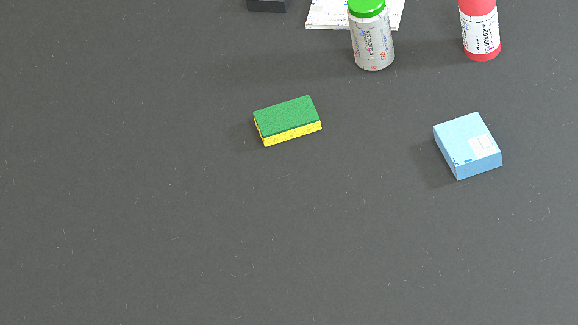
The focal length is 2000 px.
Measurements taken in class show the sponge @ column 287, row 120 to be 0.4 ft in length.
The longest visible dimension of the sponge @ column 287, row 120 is 0.4 ft.
